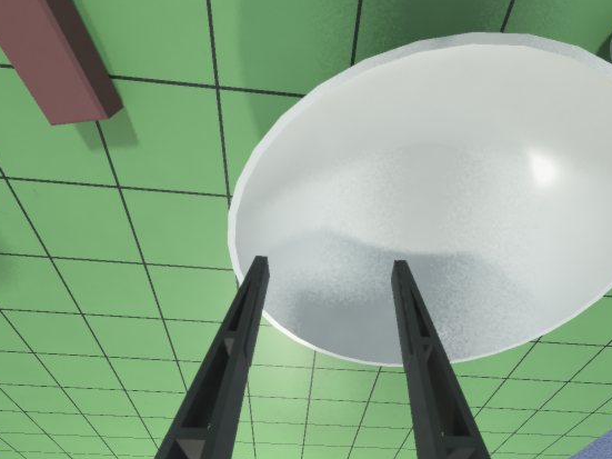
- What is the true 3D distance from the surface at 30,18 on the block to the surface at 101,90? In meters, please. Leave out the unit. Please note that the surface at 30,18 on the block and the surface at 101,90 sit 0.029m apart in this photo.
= 0.029
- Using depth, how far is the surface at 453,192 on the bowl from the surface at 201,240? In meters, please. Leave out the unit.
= 0.145
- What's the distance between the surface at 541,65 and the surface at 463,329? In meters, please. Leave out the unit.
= 0.15
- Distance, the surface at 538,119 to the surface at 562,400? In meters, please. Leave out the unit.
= 0.314
